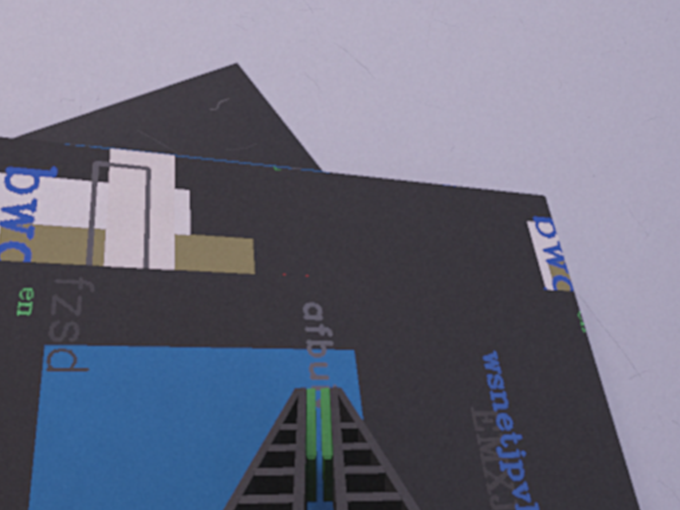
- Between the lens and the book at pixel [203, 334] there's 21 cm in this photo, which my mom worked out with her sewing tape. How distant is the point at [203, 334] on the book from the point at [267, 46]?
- roughly 16.7 cm
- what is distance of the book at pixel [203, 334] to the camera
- 21 cm
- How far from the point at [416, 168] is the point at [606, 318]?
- roughly 11.2 cm
